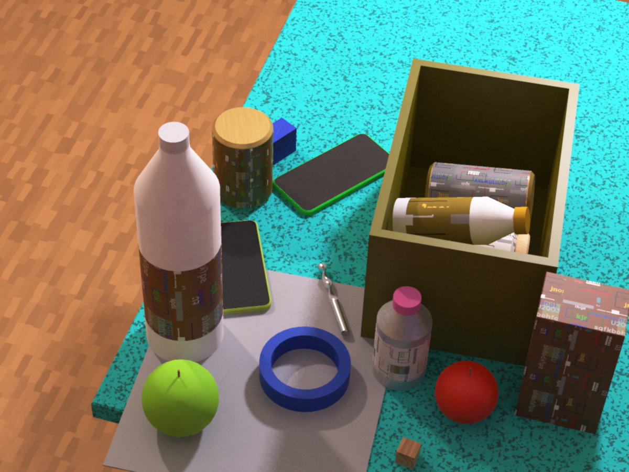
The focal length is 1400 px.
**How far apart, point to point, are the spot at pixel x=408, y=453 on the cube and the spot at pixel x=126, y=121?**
1.71 m

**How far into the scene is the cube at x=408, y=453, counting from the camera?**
1.48 m

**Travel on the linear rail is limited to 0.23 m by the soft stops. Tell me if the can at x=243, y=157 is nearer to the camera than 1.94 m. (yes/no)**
yes

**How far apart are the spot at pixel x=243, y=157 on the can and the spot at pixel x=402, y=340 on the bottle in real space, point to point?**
0.33 m

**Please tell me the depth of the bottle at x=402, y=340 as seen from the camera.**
1.5 m

